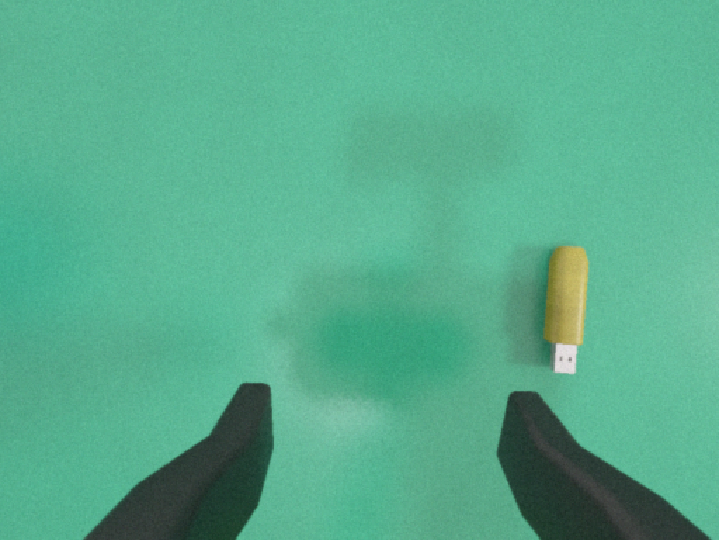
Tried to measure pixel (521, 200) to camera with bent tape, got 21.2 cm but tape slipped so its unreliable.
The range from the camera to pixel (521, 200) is 17.2 cm.
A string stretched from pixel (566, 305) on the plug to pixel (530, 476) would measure 9.2 cm.
